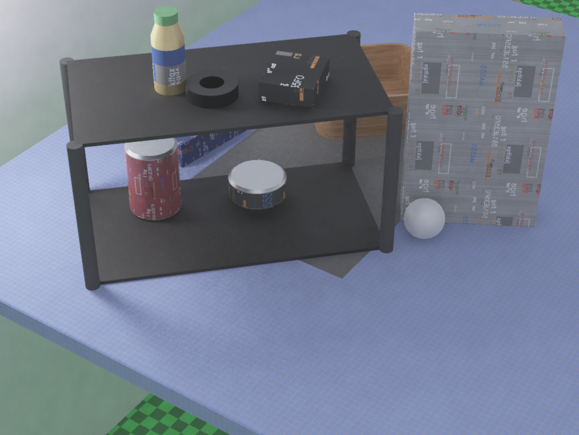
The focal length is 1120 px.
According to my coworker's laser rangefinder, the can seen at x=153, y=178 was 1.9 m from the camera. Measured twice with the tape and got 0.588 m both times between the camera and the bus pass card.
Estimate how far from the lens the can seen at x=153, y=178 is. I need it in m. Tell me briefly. The can seen at x=153, y=178 has a depth from the camera of 1.9 meters.
